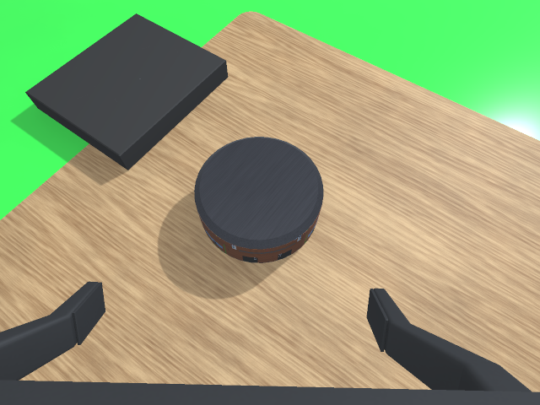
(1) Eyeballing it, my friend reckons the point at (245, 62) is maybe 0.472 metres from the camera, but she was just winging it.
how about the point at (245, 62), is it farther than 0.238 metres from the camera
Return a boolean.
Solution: true
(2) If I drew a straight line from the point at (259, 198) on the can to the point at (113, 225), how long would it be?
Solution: 0.11 metres
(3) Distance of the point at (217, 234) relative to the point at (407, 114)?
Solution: 0.2 metres
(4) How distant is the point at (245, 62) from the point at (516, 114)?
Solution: 0.244 metres
